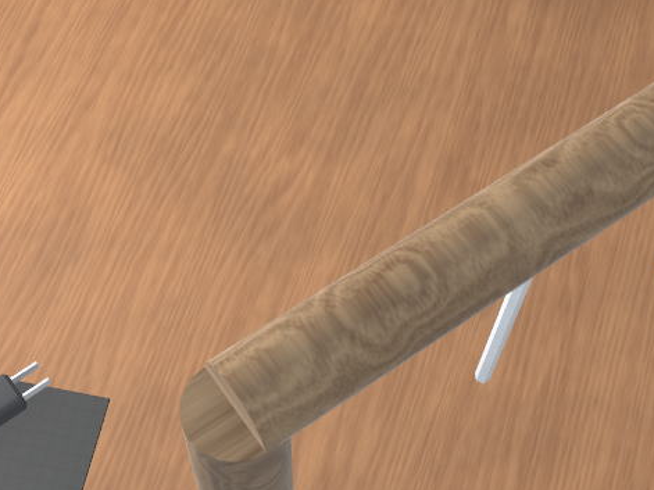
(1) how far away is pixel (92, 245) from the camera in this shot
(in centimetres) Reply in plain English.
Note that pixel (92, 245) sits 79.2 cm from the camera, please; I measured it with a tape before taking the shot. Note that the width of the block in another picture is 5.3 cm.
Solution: The depth at pixel (92, 245) is 79.2 cm.
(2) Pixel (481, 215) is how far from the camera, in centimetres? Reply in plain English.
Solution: The depth at pixel (481, 215) is 28.8 cm.
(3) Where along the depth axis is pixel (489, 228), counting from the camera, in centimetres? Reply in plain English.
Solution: Relative to the camera, pixel (489, 228) sits at a depth of 28.6 cm.
